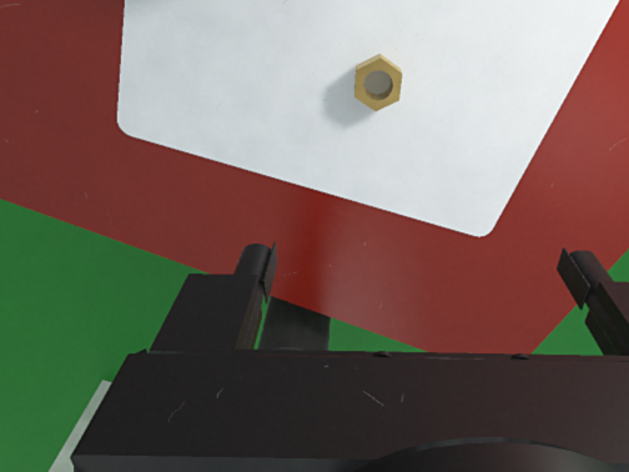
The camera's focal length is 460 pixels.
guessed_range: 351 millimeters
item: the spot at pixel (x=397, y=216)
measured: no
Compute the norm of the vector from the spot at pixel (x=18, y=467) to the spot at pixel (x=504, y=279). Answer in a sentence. They're about 2177 millimeters apart.
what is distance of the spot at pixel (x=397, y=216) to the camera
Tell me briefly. Somewhere near 468 millimeters.
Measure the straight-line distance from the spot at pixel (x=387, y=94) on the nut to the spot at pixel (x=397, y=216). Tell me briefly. Close to 129 millimeters.
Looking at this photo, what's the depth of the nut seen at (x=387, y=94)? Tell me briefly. Roughly 390 millimeters from the viewpoint.
